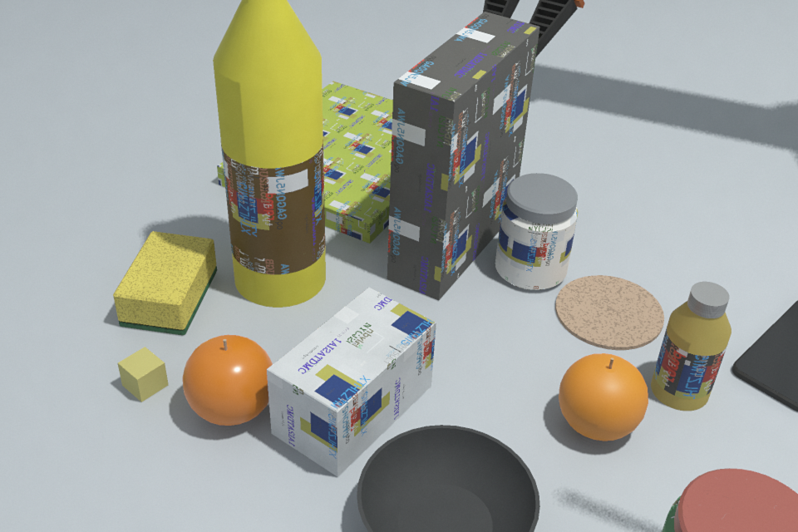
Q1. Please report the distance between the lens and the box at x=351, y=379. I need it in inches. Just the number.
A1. 28.4

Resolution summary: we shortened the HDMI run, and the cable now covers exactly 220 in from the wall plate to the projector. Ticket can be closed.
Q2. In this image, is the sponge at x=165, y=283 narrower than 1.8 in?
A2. No.

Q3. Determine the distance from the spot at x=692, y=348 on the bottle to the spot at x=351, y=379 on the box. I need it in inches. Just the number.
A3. 10.9

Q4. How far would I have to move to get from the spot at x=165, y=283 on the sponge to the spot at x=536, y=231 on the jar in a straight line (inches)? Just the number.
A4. 13.3

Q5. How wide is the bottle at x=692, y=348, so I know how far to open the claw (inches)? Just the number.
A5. 1.9

